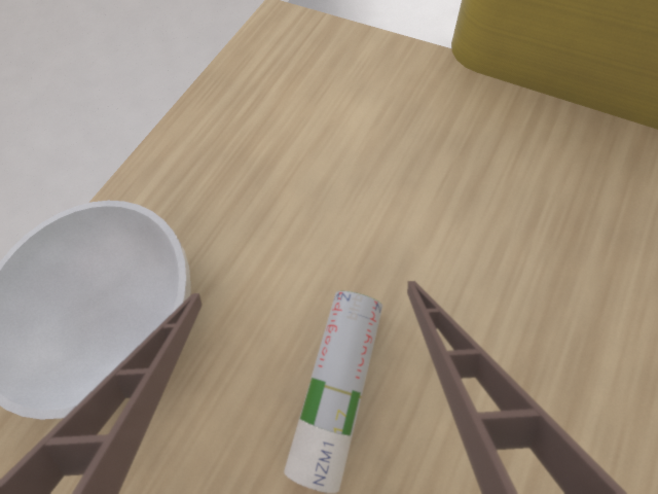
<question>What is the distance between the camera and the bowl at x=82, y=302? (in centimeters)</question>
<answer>roughly 17.3cm</answer>
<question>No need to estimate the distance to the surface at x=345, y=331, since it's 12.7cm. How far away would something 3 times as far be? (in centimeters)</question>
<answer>38.1cm</answer>
